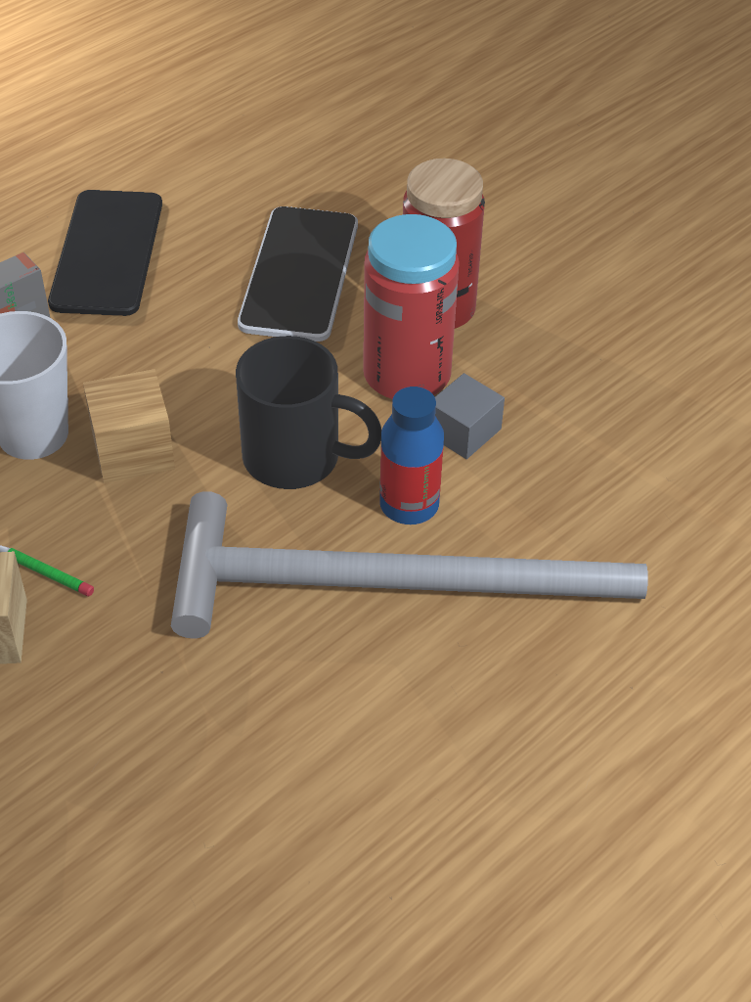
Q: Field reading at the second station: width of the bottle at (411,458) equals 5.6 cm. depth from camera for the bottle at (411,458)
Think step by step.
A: Actual size ≈ 5.6 cm (as stated)
Edge pixels: (380, 453), (442, 457)
Size in pixels = √((442 - 380)² + (457 - 453)²) = 62 px
Focal length ≈ 1530 px
Depth = focal length · actual size / size in pixels = 1530 · 5.6 / 62 = 138.2 cm
